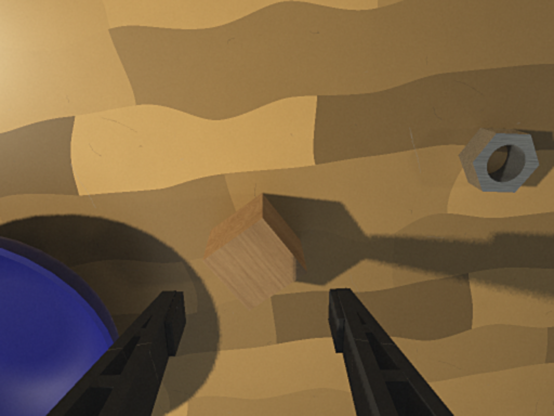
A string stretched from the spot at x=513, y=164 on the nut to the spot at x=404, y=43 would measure 2.9 inches.
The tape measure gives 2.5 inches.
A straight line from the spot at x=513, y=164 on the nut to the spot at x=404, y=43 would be 2.5 inches long.
